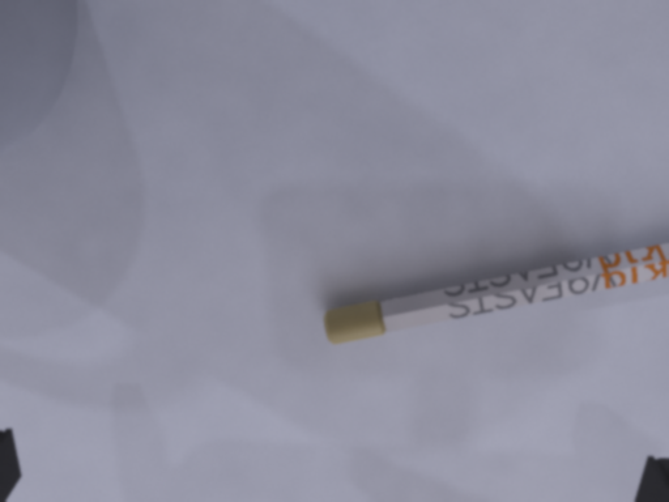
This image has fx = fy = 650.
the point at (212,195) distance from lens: 5.6 inches
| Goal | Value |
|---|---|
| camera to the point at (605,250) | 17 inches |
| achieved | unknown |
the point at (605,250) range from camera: 5.8 inches
